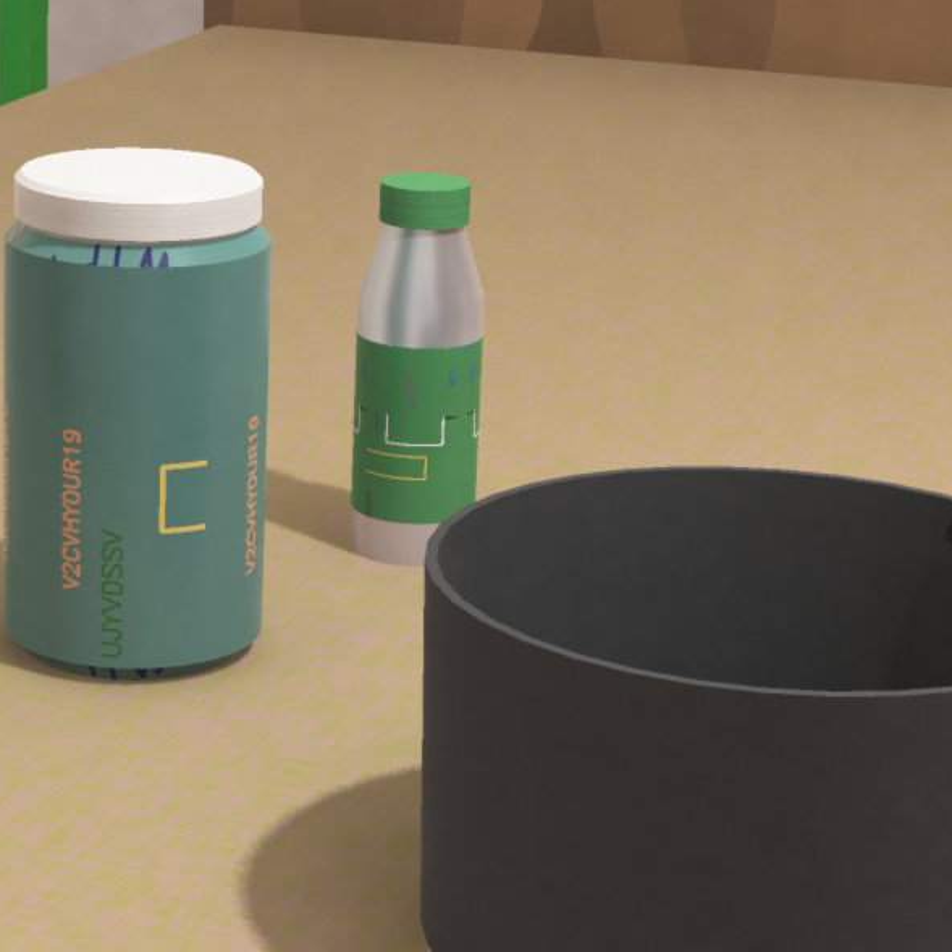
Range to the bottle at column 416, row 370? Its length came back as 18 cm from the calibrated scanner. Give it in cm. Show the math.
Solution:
Physical size = 18.0 cm (given)
Endpoints: (411, 565), (425, 172)
Size in pixels = √((425 - 411)² + (565 - 172)²) = 393 px
Focal length ≈ 3070 px
Depth = focal length · physical size / size in pixels = 3070 · 18.0 / 393 = 140.6 cm
